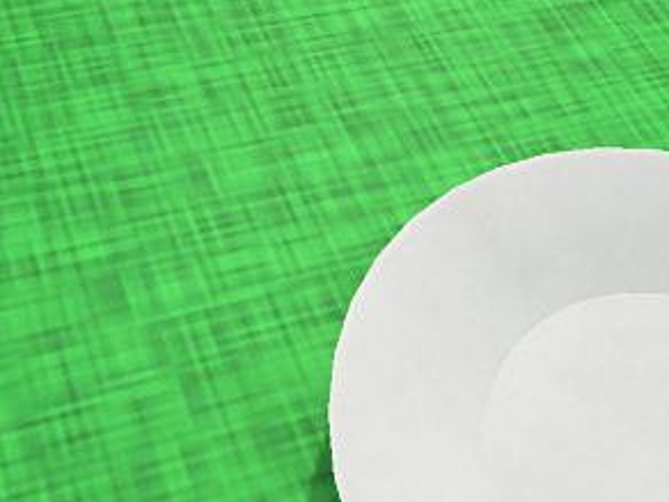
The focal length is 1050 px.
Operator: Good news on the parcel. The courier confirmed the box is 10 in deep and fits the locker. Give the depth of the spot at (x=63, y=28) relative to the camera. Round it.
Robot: 13 in
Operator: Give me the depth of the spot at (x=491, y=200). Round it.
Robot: 11 in
